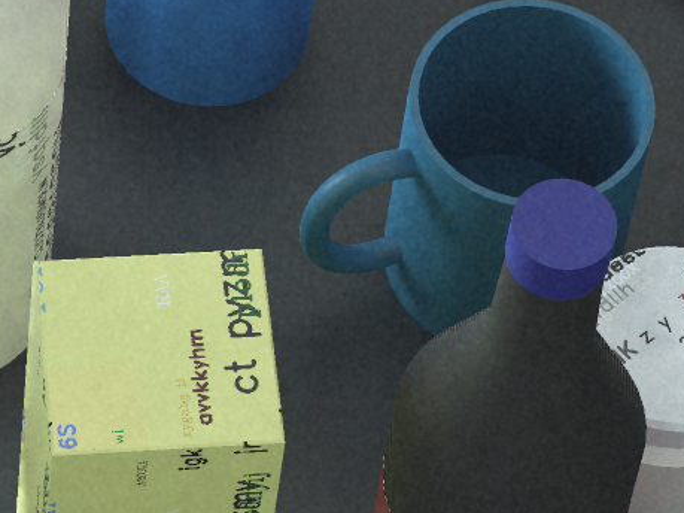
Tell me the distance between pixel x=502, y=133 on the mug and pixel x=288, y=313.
~0.1 metres
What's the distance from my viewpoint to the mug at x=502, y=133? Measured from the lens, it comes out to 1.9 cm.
That 1.9 cm doesn't fit this picture. I'd estimate 1.94 metres.
